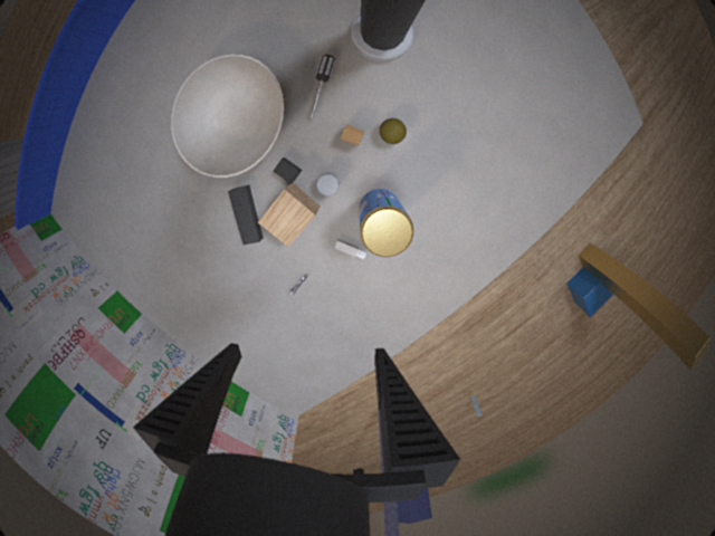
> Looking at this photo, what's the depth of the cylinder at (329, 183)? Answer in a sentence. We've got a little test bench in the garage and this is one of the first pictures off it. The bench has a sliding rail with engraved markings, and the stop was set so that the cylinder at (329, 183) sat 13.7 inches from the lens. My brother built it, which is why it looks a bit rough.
The depth is 13.7 inches.
